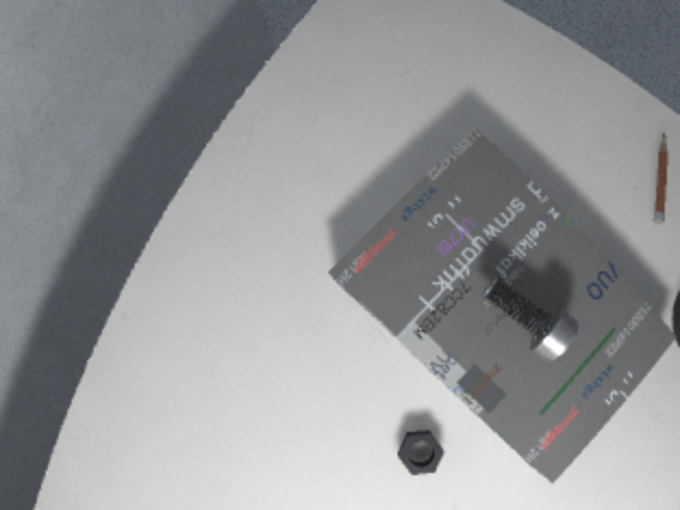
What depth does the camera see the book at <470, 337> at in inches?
14.3

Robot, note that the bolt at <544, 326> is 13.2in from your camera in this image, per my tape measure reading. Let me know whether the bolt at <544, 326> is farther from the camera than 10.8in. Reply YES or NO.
YES

